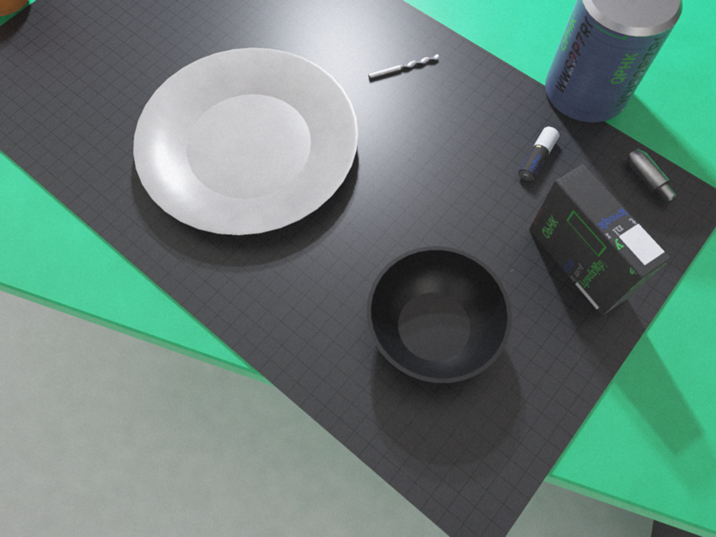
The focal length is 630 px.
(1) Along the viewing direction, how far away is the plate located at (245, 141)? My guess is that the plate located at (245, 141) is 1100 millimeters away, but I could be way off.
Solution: ~539 millimeters
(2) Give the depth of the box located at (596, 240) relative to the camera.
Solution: ~433 millimeters
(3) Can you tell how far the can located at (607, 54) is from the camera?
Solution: ~473 millimeters
